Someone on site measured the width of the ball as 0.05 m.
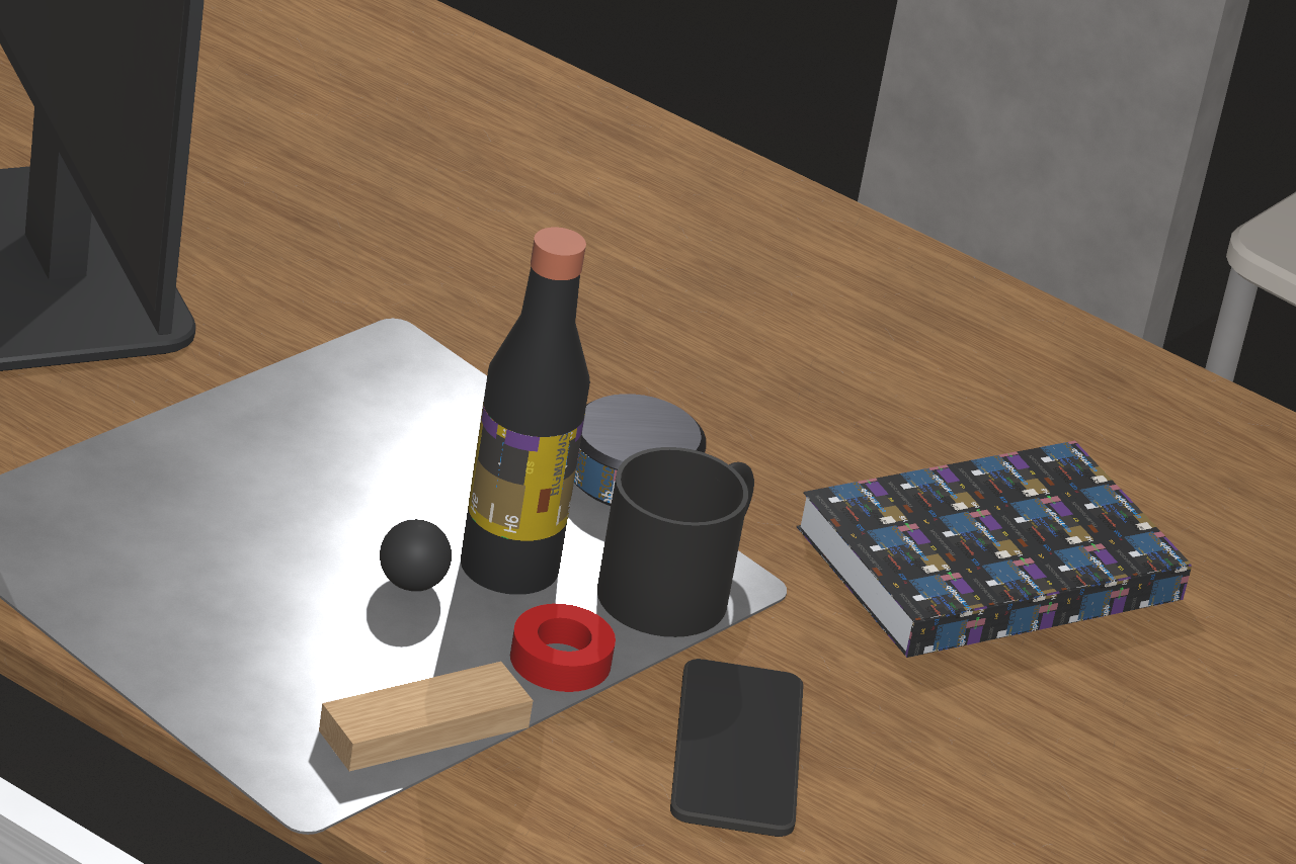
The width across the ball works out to 0.05 m.
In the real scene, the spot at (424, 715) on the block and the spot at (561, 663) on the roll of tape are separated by 0.12 m, point to point.
